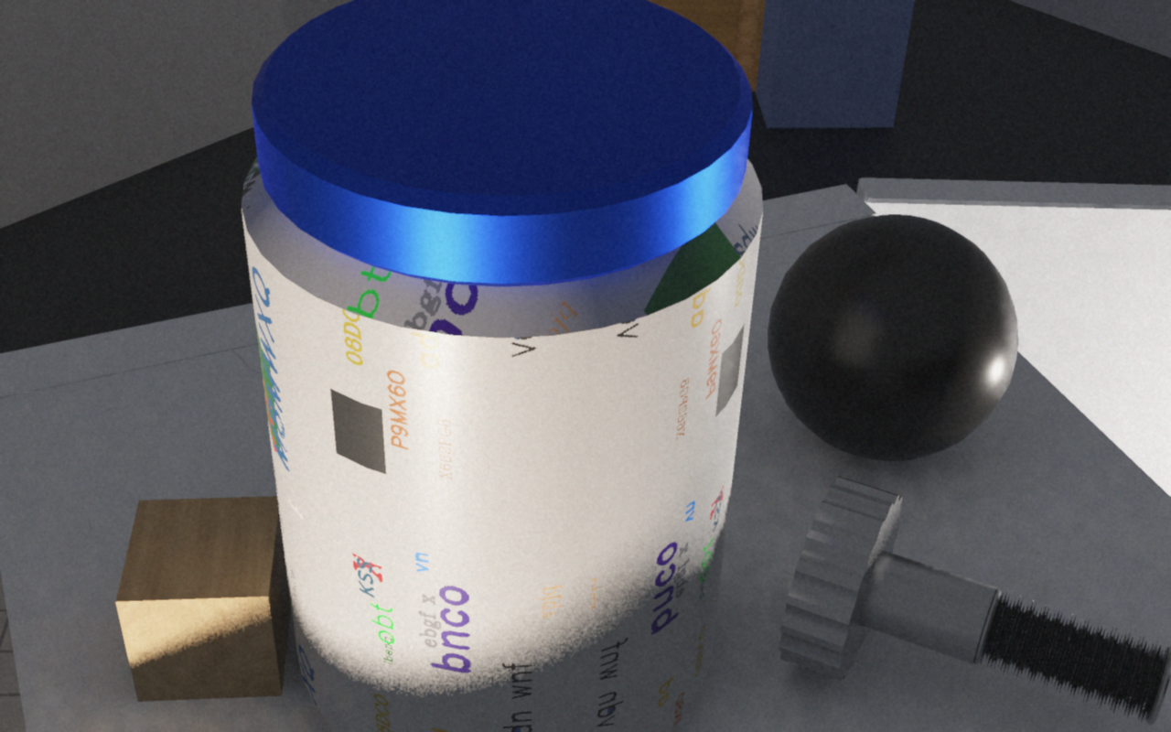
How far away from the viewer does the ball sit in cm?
32.7 centimetres.
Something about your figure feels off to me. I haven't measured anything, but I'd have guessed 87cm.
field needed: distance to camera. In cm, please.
32.7 centimetres.
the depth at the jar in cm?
21.8 centimetres.
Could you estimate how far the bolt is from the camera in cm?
29.2 centimetres.
